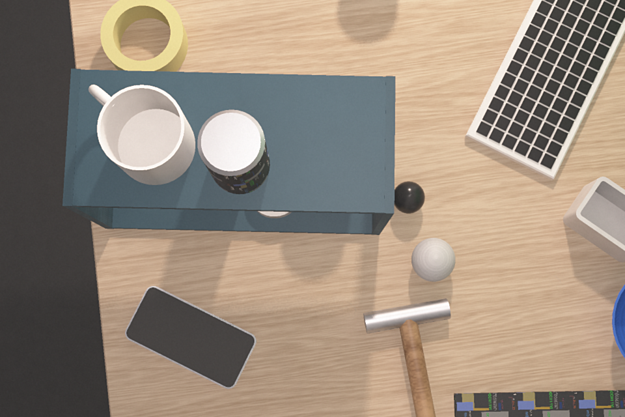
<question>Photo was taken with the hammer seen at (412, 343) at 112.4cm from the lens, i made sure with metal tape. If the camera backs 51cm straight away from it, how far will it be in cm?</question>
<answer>163.4cm</answer>
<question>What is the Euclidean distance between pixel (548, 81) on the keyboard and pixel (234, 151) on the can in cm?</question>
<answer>52.1cm</answer>
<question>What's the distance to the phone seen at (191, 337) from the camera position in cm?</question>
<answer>114.1cm</answer>
